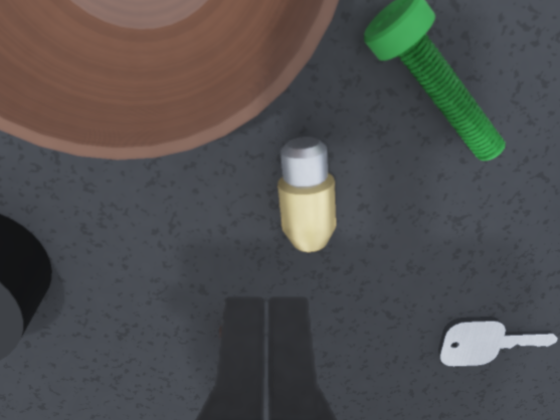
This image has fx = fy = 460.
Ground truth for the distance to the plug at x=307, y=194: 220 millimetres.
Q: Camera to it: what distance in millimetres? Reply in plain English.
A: In camera coordinates, the plug at x=307, y=194 has a depth of 220 millimetres.
